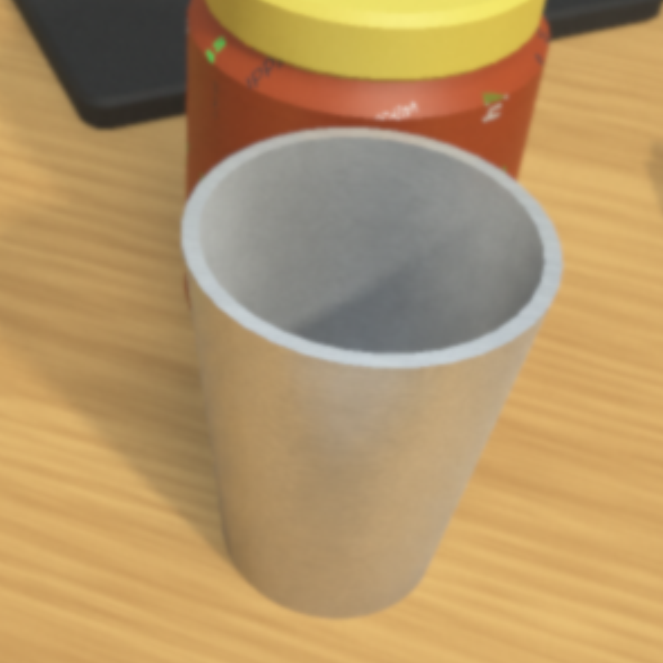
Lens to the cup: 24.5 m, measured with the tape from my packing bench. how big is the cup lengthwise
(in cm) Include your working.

24.5 m can't be right, so I'll go by the picture.
Depth ≈ 24.5 cm
Edges: (229, 554), (422, 139)
Size in pixels = √((422 − 229)² + (554 − 139)²) = 458 px
Focal length ≈ 1240 px
Physical size = depth × size in pixels / focal length = 24.5 × 458 / 1240 = 9.0 cm
